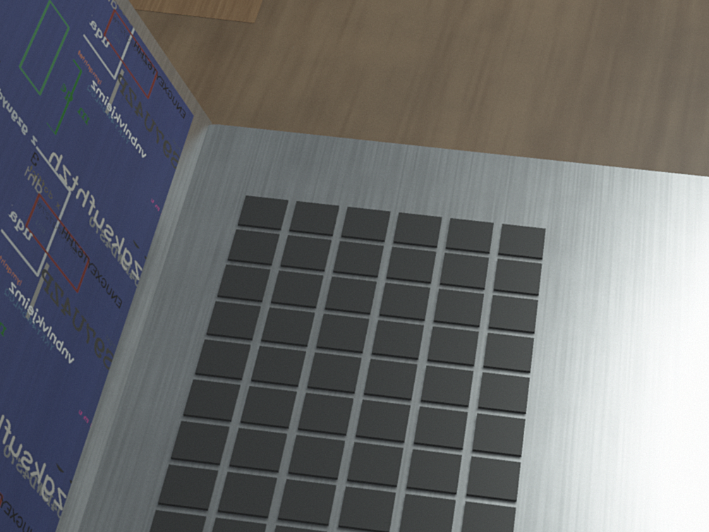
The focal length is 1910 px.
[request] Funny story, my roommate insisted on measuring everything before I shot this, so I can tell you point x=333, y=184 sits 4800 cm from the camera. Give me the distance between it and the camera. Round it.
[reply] It looks closer to 71 cm, so I'd double-check that 4800 cm.
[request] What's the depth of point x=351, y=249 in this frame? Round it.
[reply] 68 cm
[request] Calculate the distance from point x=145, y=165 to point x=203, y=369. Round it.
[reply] 9 cm
